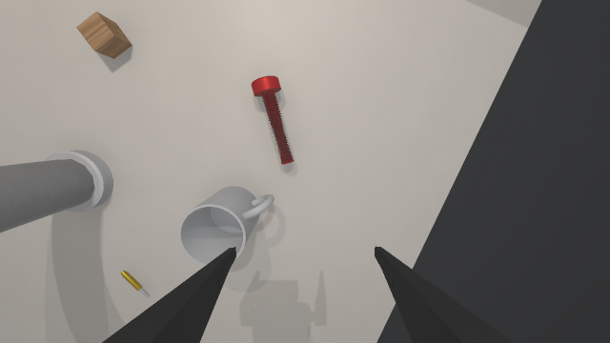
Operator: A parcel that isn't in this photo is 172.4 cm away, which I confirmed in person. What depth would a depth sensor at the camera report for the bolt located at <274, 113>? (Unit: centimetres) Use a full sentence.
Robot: Along the camera's viewing axis, the bolt located at <274, 113> is 29.8 cm out.
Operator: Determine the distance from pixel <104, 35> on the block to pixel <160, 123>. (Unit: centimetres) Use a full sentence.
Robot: Measured in 3D, the distance from pixel <104, 35> on the block to pixel <160, 123> is 11.6 cm.
